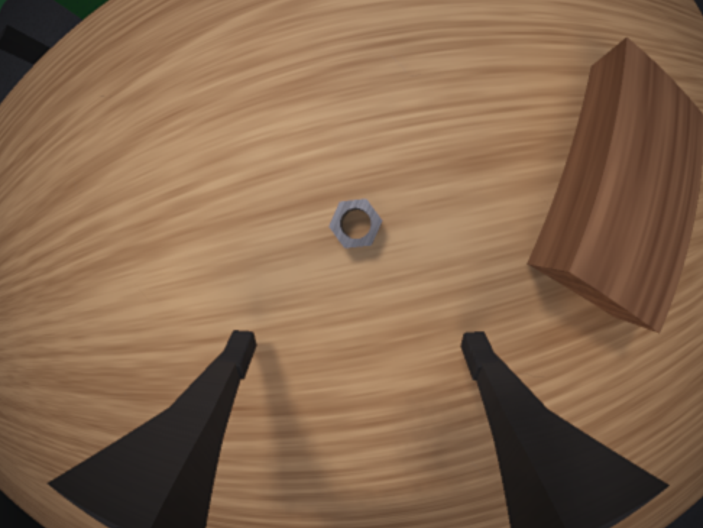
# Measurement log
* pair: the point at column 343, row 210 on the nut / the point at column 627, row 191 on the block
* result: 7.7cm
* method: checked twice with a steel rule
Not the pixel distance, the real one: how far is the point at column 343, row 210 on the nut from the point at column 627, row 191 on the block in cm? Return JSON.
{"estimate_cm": 7.7}
